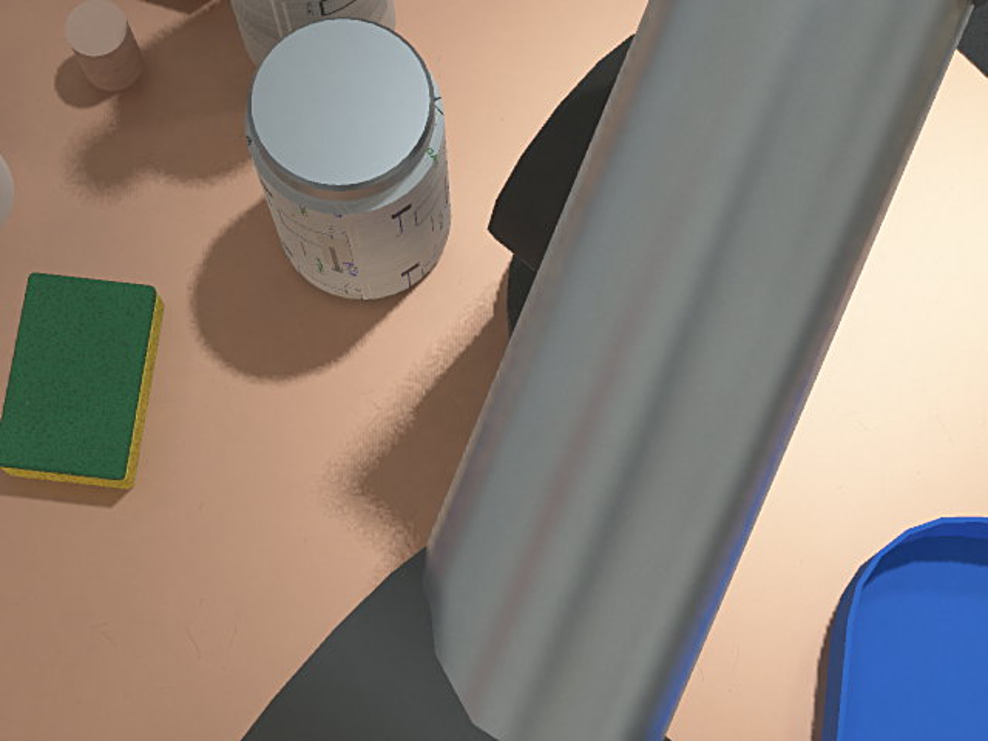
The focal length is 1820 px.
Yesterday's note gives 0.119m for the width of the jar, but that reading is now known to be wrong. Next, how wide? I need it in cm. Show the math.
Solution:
Depth: about 74.4 cm
Endpoints: (255, 165), (445, 151)
Size in the image = sqrt((445 - 255)^2 + (165 - 151)^2) = 191 px
Real size = depth * size in the image / focal length = 74.4 * 191 / 1820 = 7.8 cm
